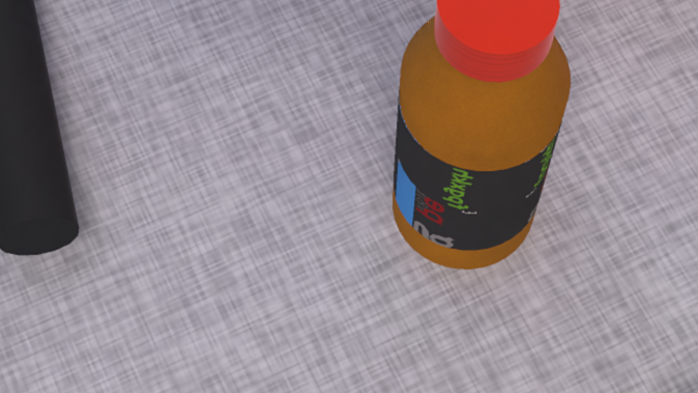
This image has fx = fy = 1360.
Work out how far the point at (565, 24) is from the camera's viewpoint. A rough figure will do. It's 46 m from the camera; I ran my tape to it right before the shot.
46 m can't be right. It looks like about 46 centimeters.
